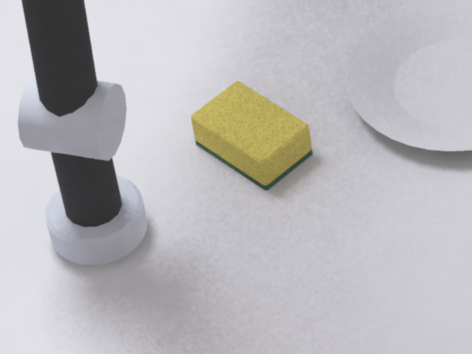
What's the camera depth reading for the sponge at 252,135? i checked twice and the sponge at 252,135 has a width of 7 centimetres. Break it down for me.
Physical size = 7.0 cm (given)
Endpoints: (230, 167), (273, 102)
Size in the image = √((273 − 230)² + (167 − 102)²) = 78 px
Focal length ≈ 2310 px
Depth = focal length × physical size ÷ size in the image = 2310 × 7.0 ÷ 78 = 207.3 cm
